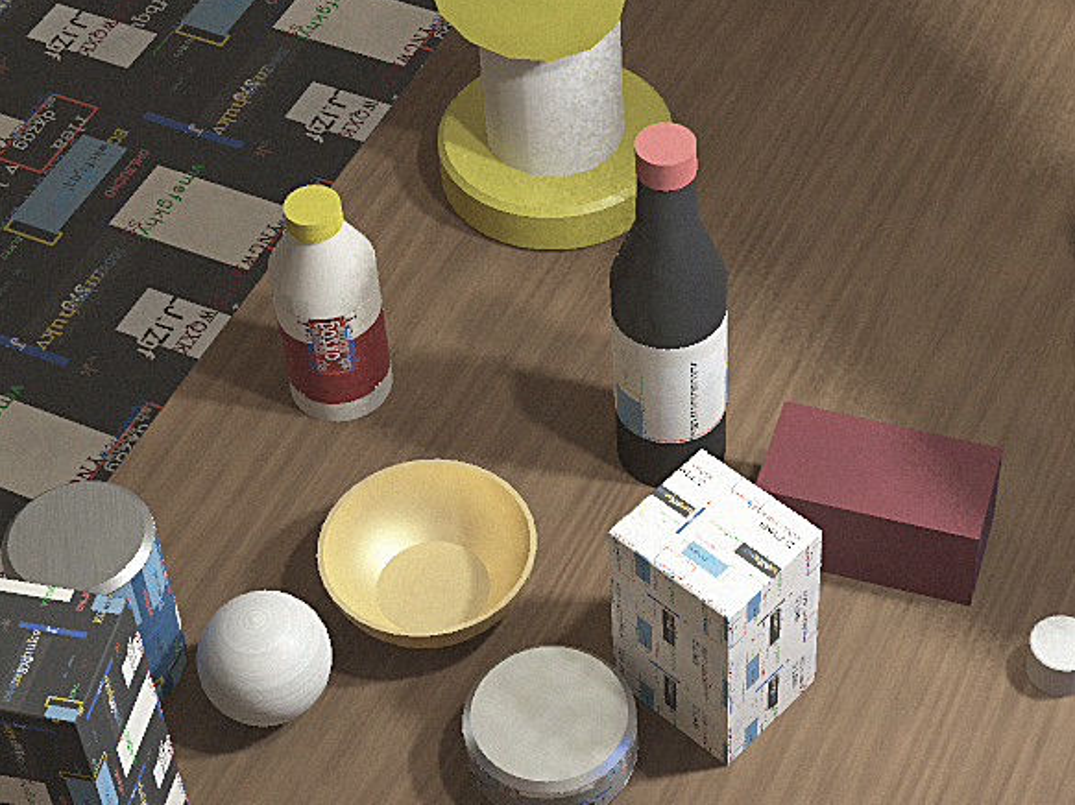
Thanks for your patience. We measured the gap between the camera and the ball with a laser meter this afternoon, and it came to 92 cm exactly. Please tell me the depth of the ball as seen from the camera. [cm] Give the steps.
Depth = 92.0 cm (from the question)
So the depth is 92.0 cm.
